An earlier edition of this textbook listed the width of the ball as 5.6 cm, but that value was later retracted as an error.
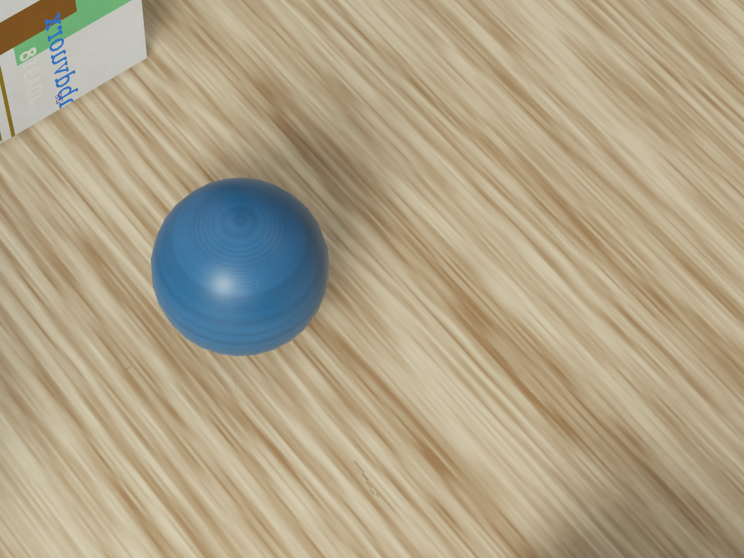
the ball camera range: 33 cm
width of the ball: 3.3 cm
